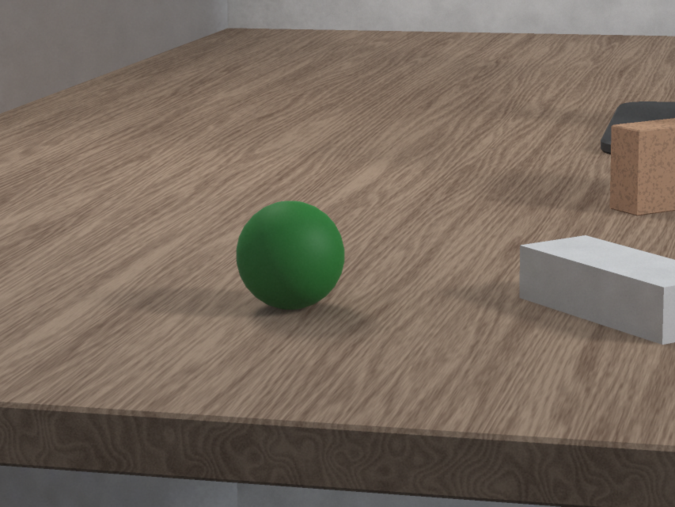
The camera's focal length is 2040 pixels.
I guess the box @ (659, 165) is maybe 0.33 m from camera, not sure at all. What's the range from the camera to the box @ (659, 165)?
1.298 m
